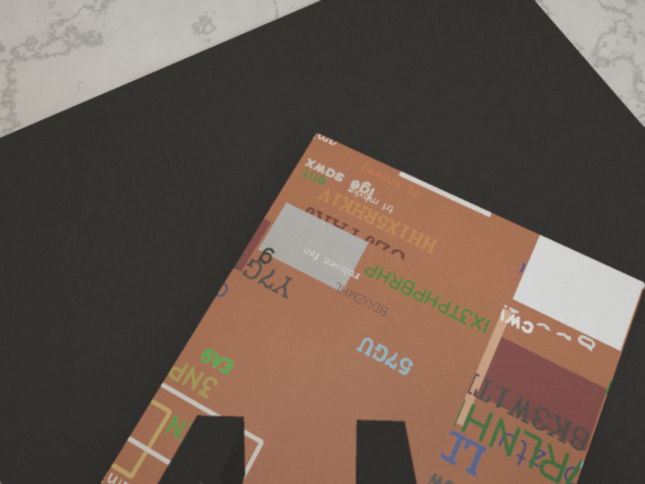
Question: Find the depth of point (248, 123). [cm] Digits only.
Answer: 28.3

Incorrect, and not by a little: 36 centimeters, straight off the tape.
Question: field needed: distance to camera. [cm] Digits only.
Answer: 36

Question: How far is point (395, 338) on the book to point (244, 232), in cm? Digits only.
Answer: 10.8

